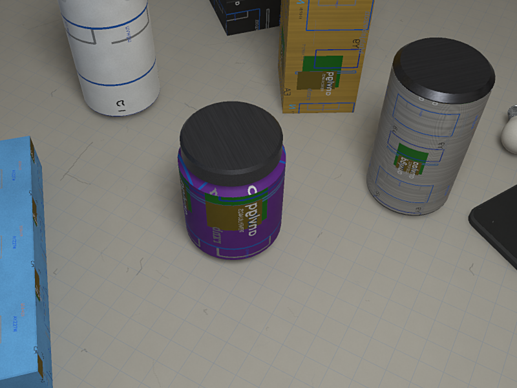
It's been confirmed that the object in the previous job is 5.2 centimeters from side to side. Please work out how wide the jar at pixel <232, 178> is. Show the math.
Distance from the camera ≈ 39.0 cm
Edge pixels: (180, 180), (284, 180)
Apparent size = 284 - 180 = 104 px
Focal length ≈ 600 px
True size = distance from the camera × apparent size / focal length = 39.0 × 104 / 600 = 6.8 cm
